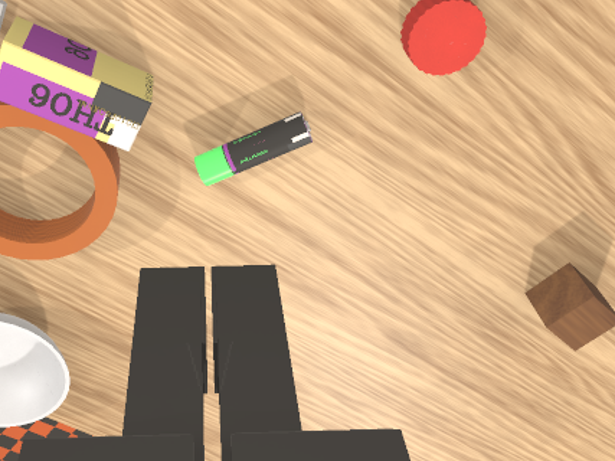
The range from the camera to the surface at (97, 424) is 51 cm.
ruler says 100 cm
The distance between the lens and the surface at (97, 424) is 100 cm.
